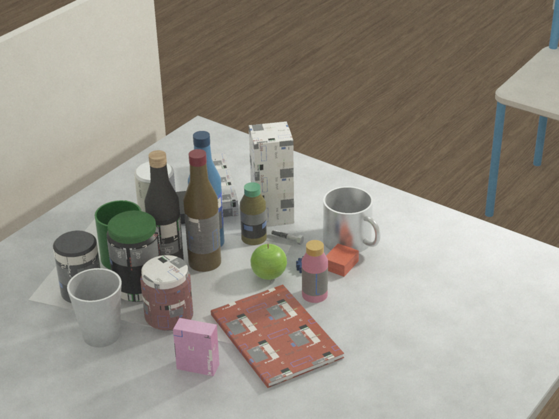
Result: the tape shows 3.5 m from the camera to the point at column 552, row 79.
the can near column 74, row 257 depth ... 1.9 m
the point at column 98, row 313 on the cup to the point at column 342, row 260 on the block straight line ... 0.5 m
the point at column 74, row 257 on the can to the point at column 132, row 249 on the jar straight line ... 0.1 m
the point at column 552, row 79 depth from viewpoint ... 3.5 m
